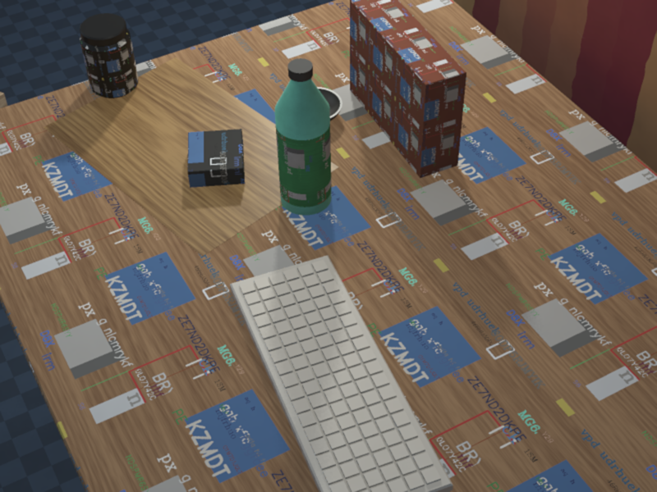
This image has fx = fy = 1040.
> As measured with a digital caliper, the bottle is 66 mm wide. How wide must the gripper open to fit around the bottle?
66 mm.
